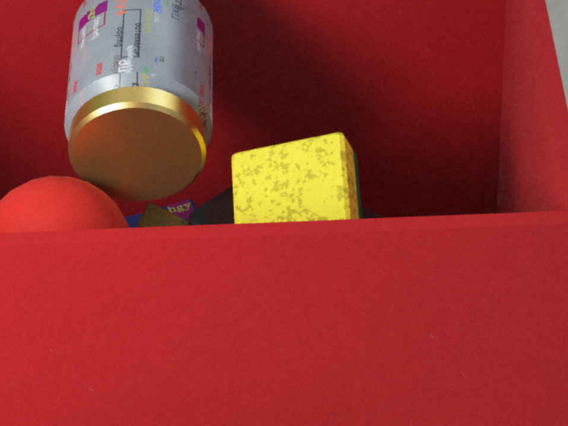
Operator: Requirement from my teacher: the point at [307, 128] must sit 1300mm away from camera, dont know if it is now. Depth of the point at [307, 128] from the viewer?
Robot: 1030mm
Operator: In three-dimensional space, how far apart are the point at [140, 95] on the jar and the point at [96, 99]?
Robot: 22mm
